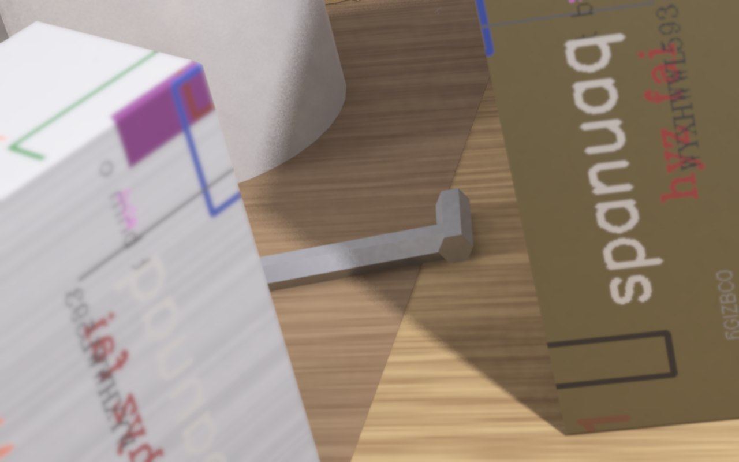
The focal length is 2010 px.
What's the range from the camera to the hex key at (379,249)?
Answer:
~502 mm
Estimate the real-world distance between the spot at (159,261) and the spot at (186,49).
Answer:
~275 mm
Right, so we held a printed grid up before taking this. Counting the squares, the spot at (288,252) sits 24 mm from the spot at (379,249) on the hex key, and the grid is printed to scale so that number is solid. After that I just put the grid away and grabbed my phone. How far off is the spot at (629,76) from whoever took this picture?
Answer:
~391 mm
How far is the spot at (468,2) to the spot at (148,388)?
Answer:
~376 mm
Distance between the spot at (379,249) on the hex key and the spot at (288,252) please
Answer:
24 mm
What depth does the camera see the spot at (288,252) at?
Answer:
~517 mm
